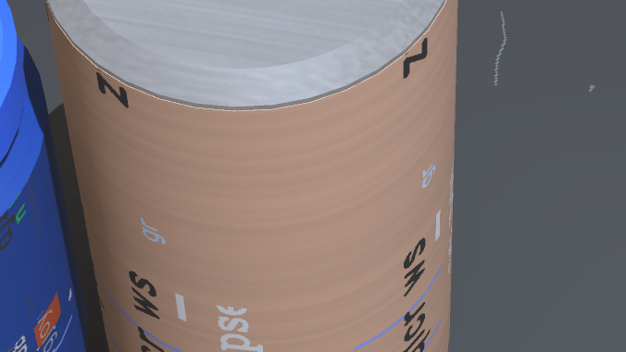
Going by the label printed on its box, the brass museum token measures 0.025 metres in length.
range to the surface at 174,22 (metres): 0.368
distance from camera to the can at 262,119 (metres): 0.366
